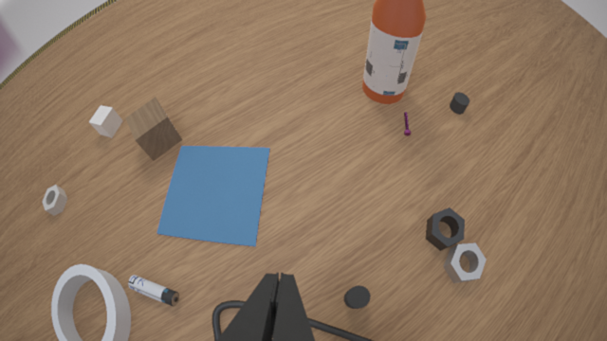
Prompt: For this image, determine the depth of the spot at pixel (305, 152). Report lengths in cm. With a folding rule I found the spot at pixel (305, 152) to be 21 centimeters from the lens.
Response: 21cm

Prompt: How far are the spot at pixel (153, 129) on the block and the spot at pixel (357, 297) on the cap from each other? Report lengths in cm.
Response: 18.3cm

